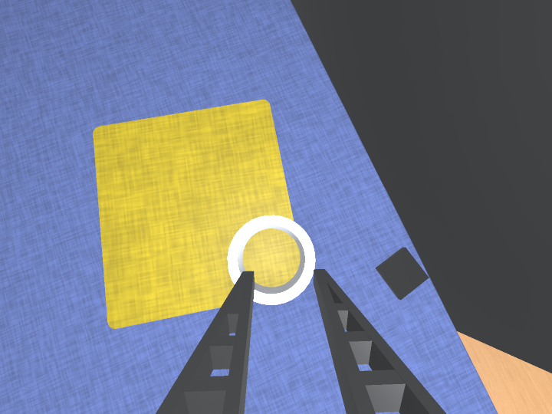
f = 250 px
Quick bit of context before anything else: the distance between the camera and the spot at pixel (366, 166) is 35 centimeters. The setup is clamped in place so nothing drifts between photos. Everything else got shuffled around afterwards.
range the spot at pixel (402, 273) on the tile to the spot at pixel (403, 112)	57.8 centimeters
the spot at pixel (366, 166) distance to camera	35 centimeters
